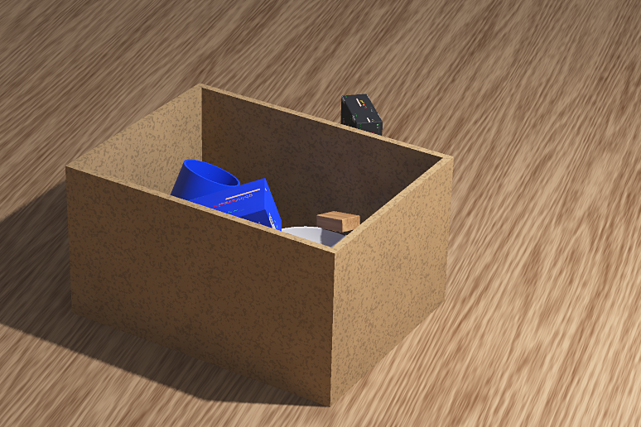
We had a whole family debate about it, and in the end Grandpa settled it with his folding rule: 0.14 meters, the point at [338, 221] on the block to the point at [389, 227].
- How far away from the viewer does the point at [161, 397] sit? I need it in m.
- 2.36 meters
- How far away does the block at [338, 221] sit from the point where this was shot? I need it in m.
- 2.48 meters
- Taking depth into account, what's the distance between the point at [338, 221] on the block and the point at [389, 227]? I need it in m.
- 0.14 meters
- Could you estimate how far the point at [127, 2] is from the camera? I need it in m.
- 3.44 meters
